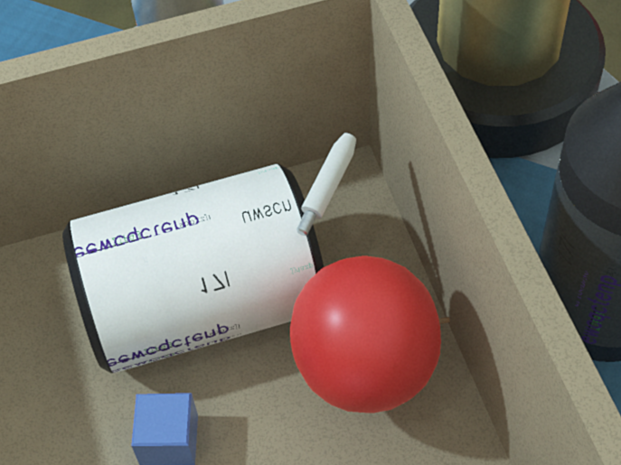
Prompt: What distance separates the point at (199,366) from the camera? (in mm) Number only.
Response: 553

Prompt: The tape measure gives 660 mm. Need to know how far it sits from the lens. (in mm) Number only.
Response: 660

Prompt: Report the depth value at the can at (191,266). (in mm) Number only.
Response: 601

